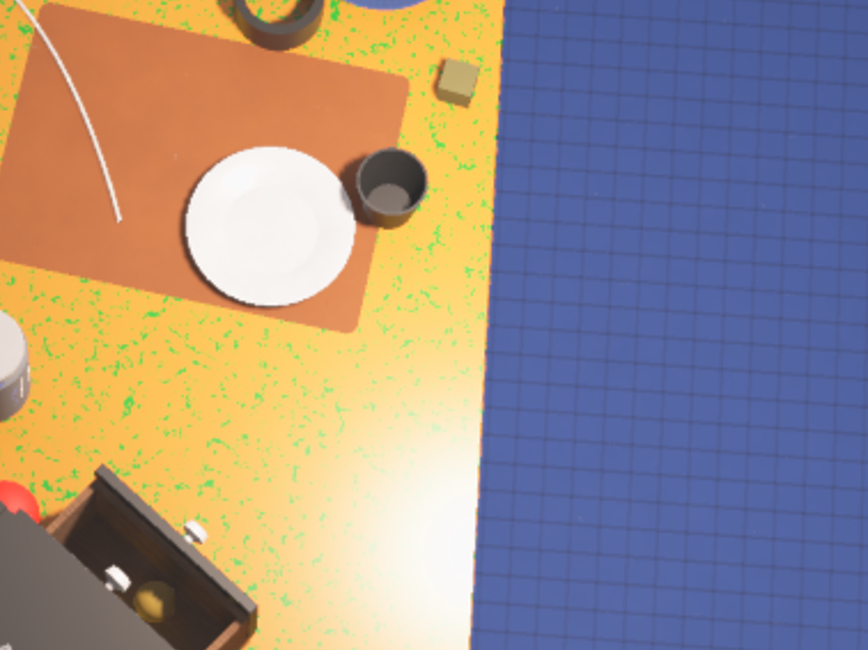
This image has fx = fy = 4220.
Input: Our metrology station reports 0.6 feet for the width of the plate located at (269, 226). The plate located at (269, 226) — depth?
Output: ~15.3 feet
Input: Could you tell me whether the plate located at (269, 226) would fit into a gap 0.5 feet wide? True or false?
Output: False
